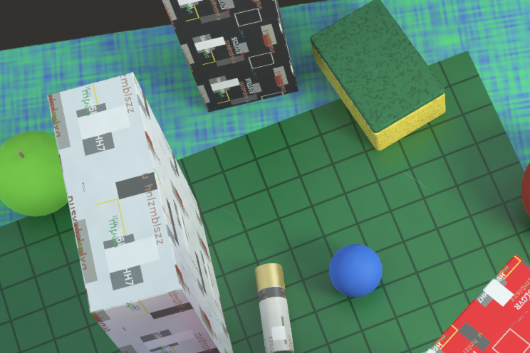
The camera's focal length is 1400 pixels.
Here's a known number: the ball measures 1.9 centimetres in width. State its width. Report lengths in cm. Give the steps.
Real size = 1.9 cm (from the question)
Answer: 1.9 cm
